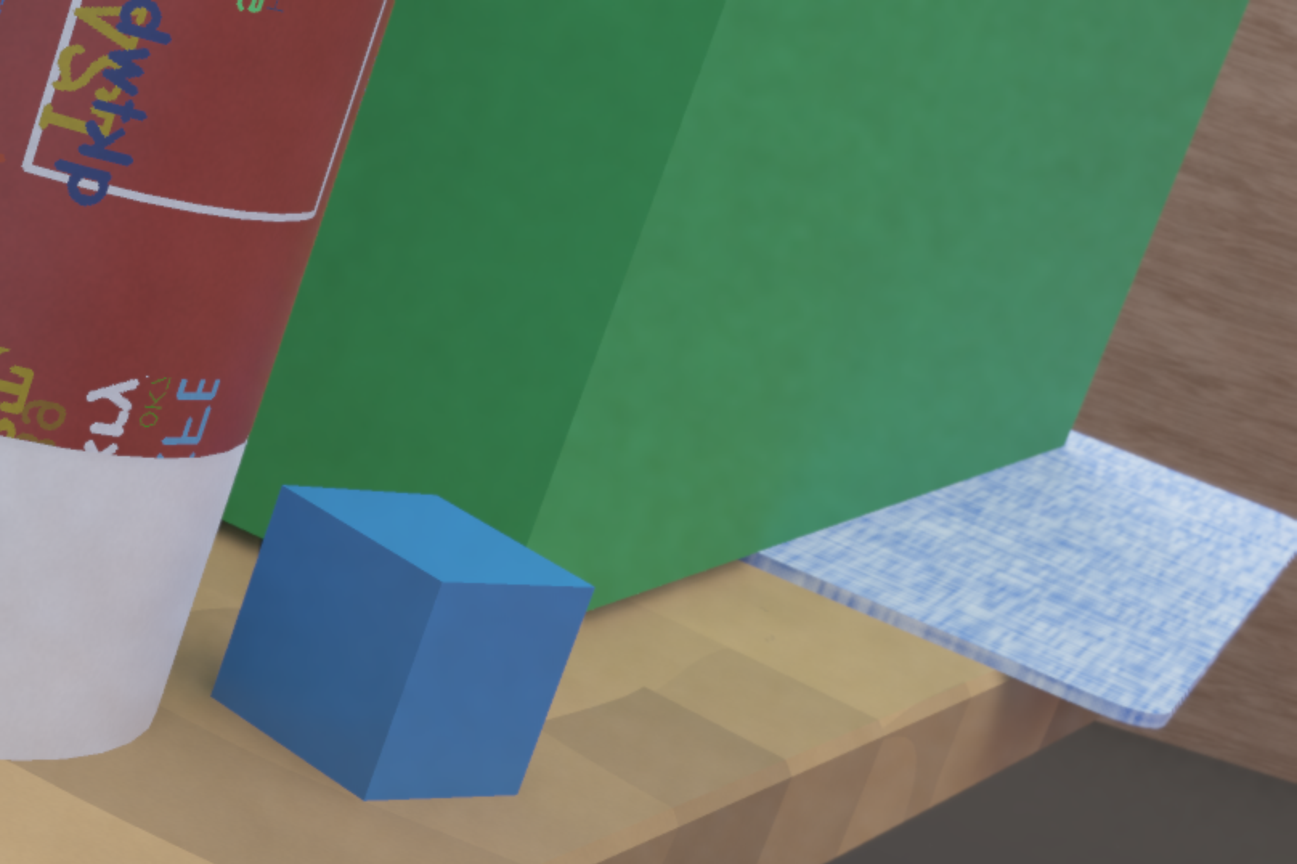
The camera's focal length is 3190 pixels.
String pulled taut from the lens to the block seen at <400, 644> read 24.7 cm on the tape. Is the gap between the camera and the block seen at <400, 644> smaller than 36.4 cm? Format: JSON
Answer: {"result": true}
